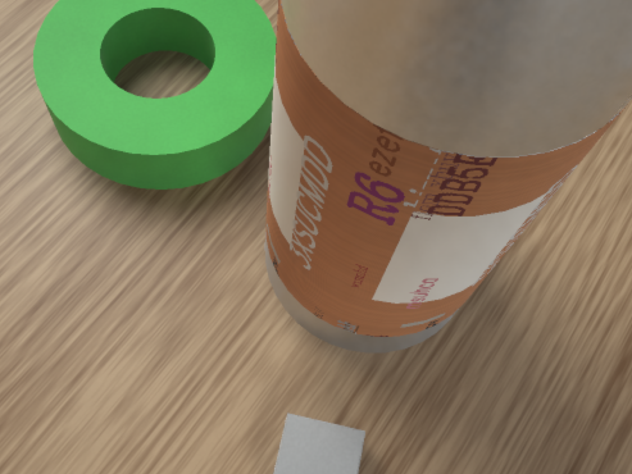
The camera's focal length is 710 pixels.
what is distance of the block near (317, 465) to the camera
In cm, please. 16.6 centimeters
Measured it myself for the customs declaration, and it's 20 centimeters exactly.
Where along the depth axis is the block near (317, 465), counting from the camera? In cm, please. 20 centimeters
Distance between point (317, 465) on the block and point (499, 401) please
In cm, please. 6.5 centimeters
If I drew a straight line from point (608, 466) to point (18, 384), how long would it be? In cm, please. 18.2 centimeters
